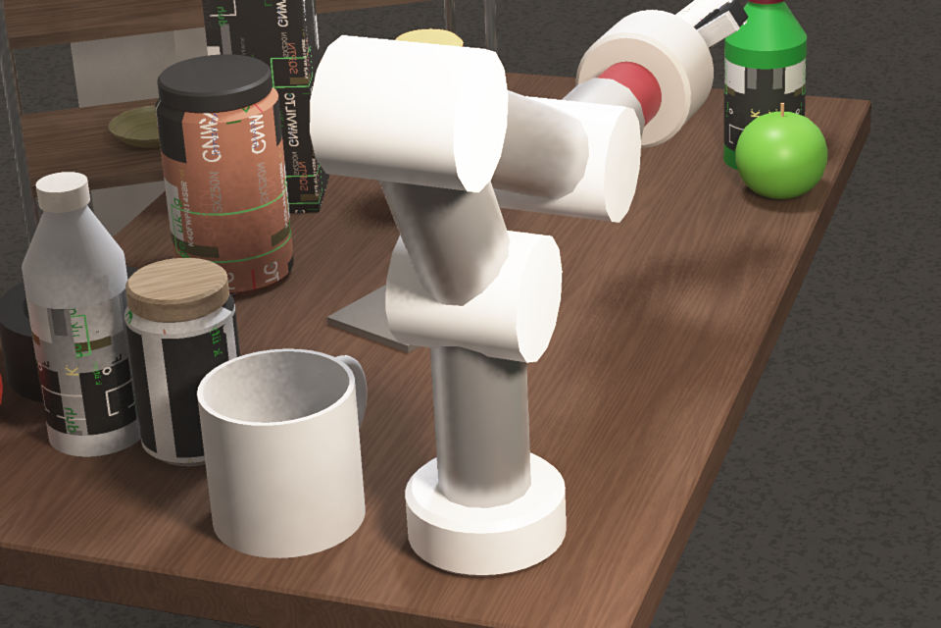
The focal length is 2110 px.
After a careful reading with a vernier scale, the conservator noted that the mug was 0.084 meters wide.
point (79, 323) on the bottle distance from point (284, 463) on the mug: 0.173 meters
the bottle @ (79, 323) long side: 0.17 meters
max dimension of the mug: 0.118 meters
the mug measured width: 0.084 meters
